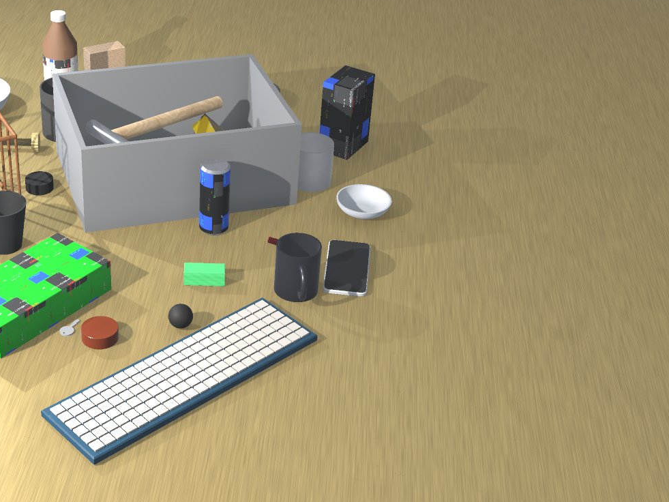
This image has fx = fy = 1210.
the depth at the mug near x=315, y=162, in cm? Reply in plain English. It's 228 cm away.
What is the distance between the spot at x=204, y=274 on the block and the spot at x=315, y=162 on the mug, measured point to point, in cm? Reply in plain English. Close to 37 cm.
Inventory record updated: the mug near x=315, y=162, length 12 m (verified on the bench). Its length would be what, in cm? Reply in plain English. That 12 m doesn't fit this picture. I'd estimate 12 cm.
